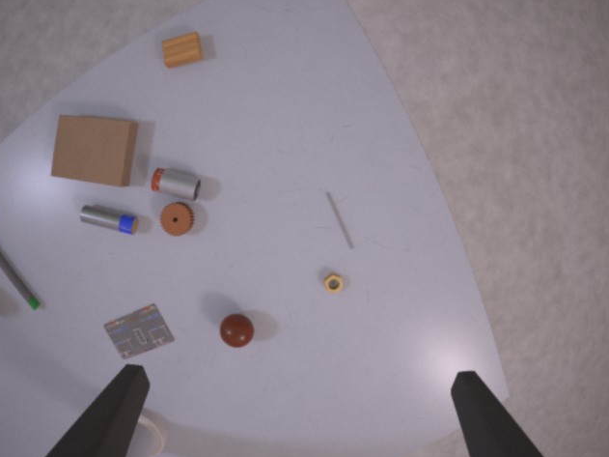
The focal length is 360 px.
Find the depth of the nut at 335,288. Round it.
roughly 41cm

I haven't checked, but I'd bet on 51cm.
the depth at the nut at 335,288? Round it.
roughly 41cm

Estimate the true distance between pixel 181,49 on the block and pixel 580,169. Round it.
roughly 169cm

